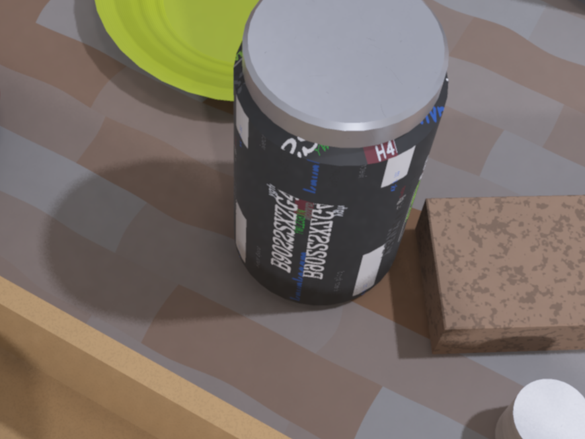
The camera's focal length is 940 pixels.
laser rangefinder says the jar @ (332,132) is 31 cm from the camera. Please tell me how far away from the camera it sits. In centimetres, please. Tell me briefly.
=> The depth of the jar @ (332,132) is 31 cm.
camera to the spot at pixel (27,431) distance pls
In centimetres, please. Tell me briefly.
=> In camera coordinates, the spot at pixel (27,431) has a depth of 39 cm.
